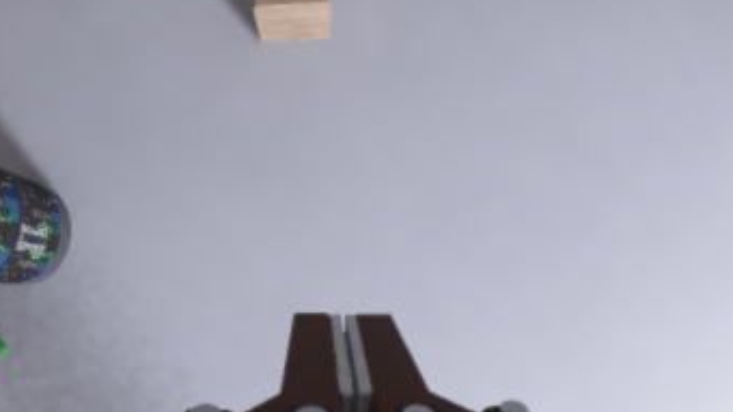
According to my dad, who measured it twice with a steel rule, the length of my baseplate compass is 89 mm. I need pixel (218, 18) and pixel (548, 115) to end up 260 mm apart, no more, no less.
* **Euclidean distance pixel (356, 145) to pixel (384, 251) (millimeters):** 68
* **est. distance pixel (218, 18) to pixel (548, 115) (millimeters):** 235
